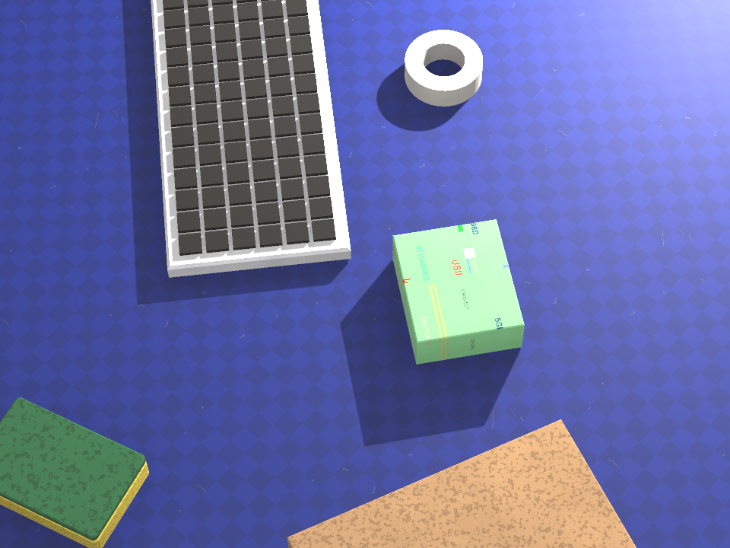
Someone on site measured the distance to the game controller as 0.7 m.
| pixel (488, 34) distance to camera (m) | 1.314 |
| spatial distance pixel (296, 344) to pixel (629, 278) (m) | 0.239 |
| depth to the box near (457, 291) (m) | 1.153 |
